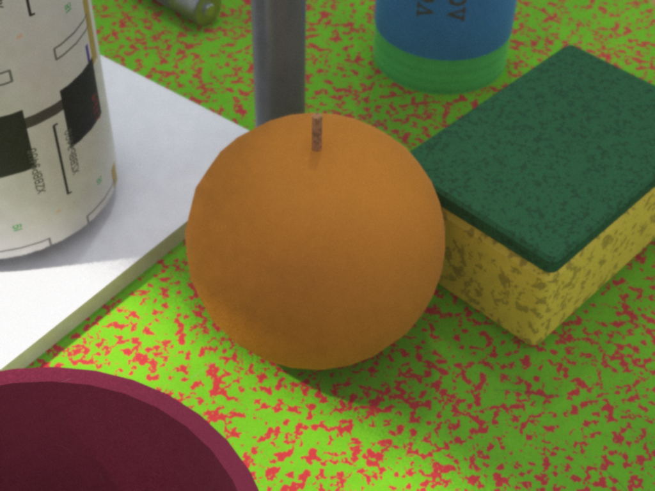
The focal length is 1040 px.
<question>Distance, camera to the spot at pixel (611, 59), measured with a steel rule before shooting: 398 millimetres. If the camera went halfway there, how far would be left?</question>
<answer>199 millimetres.</answer>
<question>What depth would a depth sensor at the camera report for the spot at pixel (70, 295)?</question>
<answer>Approximately 299 millimetres.</answer>
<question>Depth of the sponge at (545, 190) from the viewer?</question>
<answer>Approximately 289 millimetres.</answer>
